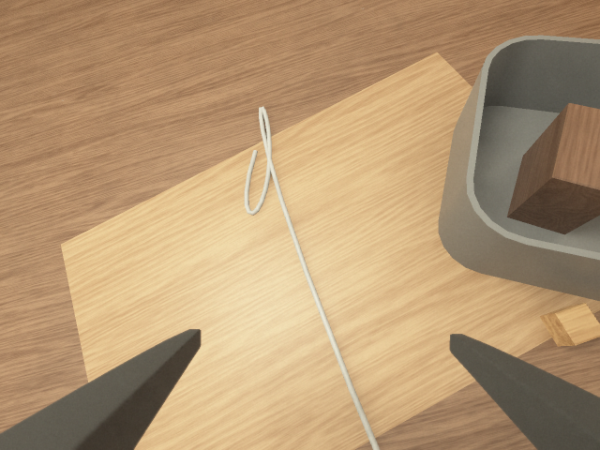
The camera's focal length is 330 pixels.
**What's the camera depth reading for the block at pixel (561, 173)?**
Roughly 19.5 centimetres

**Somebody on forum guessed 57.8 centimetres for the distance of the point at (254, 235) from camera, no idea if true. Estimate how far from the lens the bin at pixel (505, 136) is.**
Roughly 27.8 centimetres

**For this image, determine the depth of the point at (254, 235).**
Roughly 28.1 centimetres

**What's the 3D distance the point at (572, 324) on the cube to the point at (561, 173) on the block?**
Roughly 9.5 centimetres

